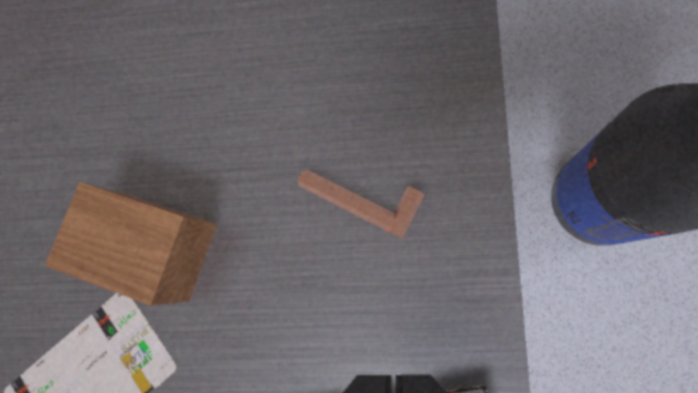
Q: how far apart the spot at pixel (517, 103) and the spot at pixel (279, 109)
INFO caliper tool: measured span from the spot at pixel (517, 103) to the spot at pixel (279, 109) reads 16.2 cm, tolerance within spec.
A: 16.2 cm
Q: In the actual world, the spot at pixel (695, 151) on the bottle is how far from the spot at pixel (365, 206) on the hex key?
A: about 19.8 cm
